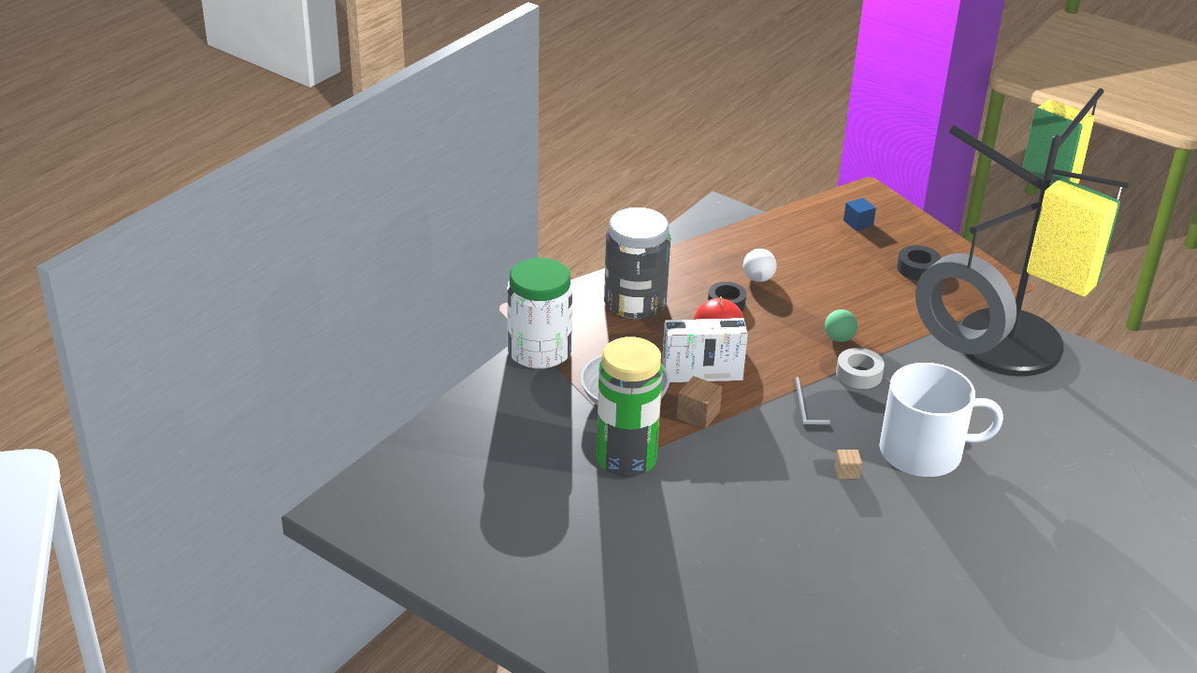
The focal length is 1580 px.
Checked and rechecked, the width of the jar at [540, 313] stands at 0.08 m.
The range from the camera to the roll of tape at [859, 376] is 1.97 m.
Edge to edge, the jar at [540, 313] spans 0.08 m.
